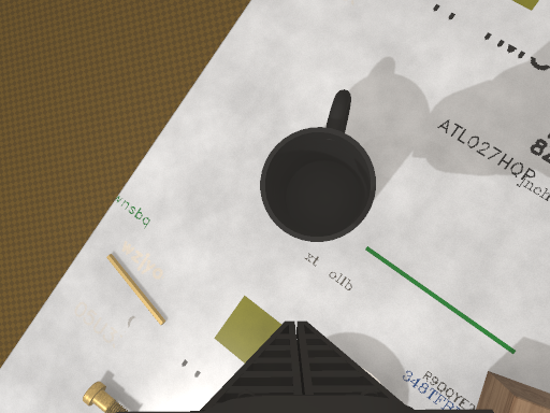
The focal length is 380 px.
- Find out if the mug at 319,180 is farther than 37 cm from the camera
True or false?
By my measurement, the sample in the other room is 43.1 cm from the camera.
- false
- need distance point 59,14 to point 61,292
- 117.9 cm
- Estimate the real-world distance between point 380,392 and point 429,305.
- 19.1 cm
